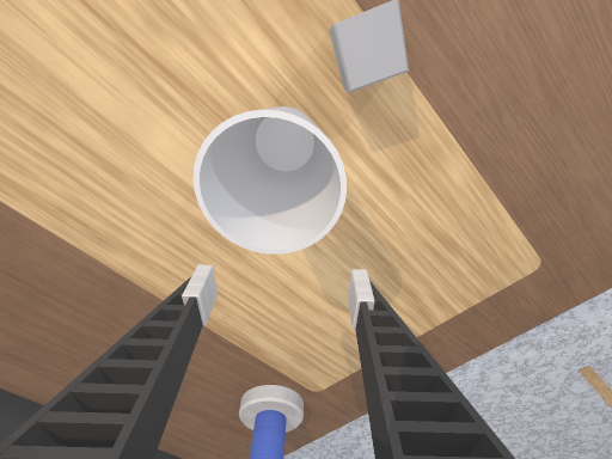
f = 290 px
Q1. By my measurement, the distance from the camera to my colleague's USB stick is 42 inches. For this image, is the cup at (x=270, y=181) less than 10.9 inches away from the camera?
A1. Yes

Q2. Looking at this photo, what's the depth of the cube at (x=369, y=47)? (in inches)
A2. 6.7

